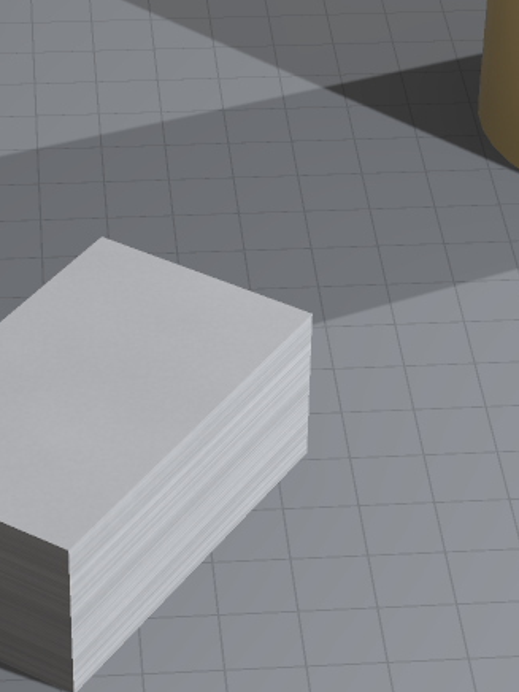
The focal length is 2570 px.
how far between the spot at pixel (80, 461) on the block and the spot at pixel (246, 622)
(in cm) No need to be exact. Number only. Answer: 4
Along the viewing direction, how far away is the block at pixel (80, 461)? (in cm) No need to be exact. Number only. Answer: 37
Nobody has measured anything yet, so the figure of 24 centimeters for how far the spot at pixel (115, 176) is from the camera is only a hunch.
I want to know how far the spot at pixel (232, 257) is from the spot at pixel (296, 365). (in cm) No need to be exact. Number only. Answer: 6
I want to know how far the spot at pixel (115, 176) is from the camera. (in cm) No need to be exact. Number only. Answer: 48
